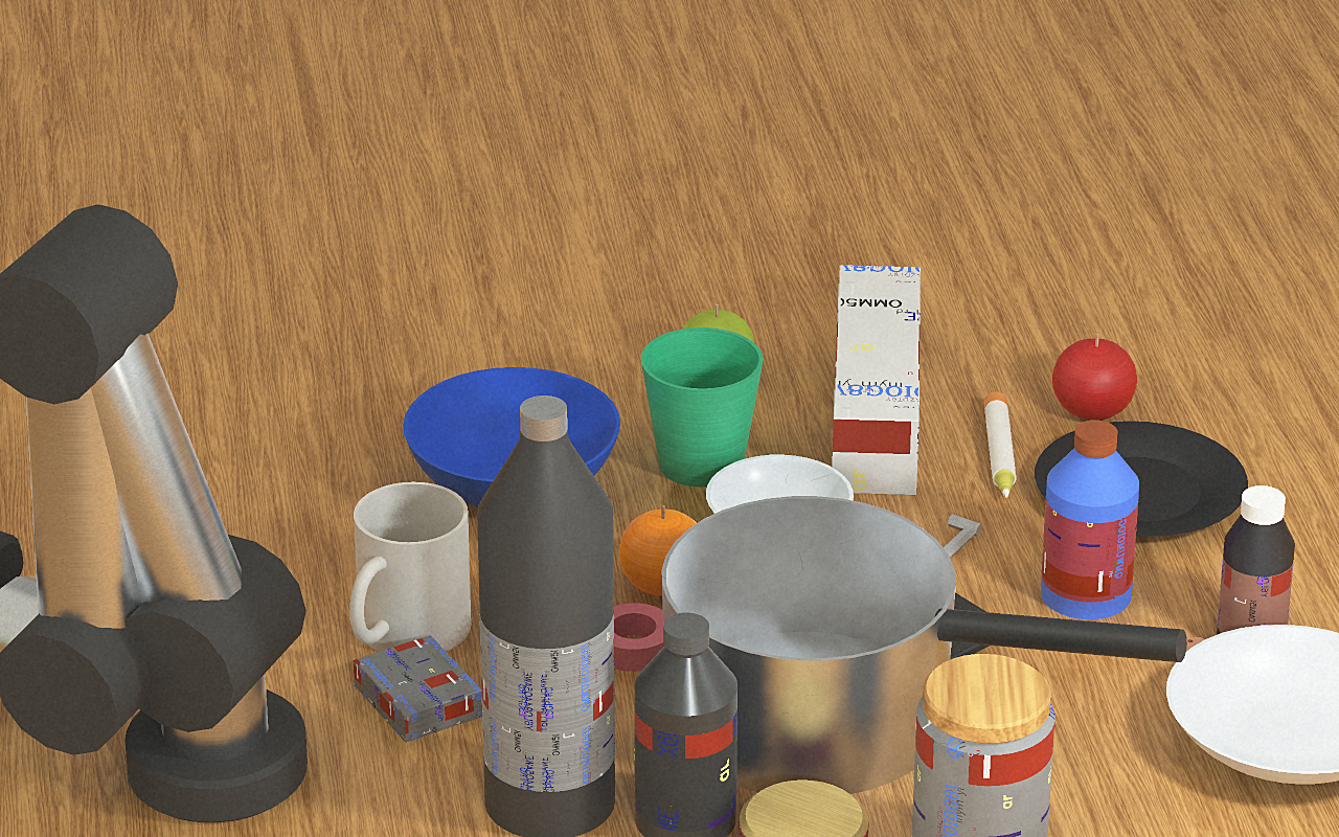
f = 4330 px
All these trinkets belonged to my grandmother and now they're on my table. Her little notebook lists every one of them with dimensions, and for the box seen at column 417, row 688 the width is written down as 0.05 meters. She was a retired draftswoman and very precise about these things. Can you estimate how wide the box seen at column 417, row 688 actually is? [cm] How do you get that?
True size ≈ 5.0 cm (from the question)
No estimate is needed, so the answer is 5.0 cm.
